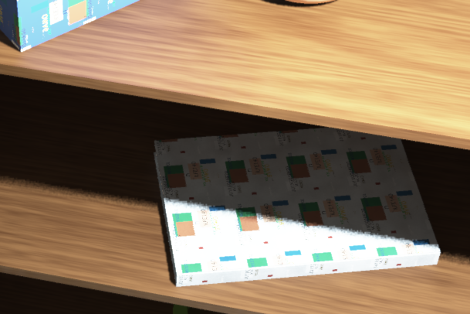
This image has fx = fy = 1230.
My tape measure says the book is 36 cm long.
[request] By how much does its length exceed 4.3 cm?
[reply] It works out to 31.7 cm.
